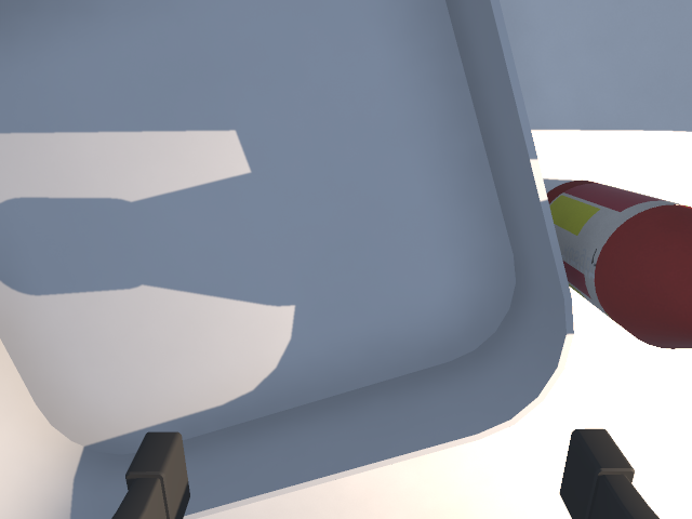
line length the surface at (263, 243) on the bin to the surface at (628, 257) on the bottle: 0.178m.
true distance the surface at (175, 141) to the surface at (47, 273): 0.107m.
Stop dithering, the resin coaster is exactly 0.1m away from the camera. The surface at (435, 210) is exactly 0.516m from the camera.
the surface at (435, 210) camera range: 0.516m.
